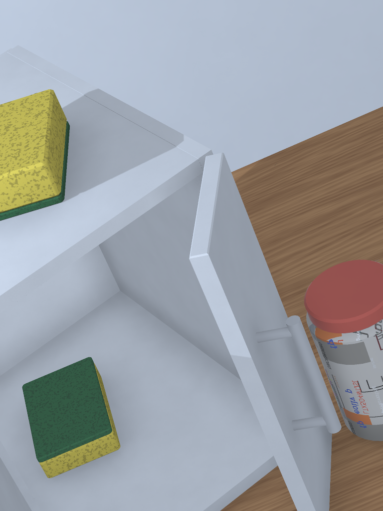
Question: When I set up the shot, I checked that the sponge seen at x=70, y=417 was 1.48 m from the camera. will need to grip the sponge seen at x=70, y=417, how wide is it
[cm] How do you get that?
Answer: Distance = 148.0 cm (given)
Edges: (31, 433), (107, 401)
Apparent size = √((107 - 31)² + (433 - 401)²) = 82 px
Focal length ≈ 1450 px
Real size = distance × apparent size / focal length = 148.0 × 82 / 1450 = 8.4 cm
